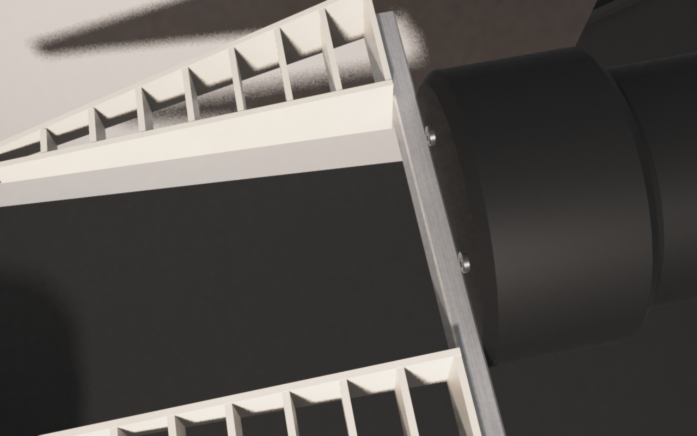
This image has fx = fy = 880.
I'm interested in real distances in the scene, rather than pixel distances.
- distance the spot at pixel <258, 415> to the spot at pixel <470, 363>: 8.7 inches
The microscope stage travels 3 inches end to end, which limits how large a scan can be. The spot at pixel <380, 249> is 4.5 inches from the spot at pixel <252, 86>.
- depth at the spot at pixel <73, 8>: 11.2 inches
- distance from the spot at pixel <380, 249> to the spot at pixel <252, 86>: 4.5 inches
